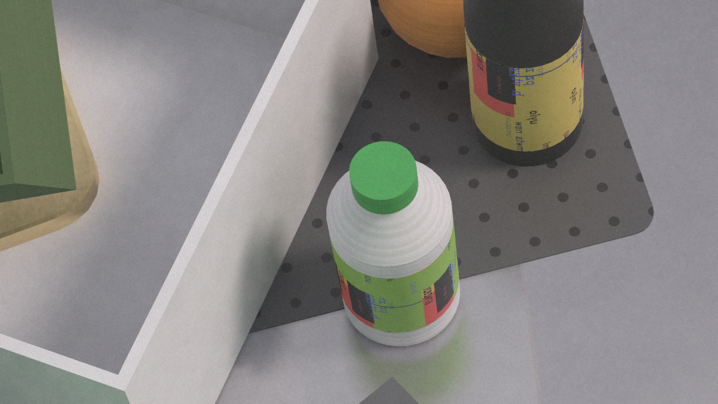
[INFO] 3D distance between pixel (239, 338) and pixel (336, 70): 5.5 inches
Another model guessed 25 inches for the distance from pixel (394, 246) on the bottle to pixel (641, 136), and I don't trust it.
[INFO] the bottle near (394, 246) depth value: 38.8 inches
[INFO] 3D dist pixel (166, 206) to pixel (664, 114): 43.2 inches
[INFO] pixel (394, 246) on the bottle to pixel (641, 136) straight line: 45.9 inches
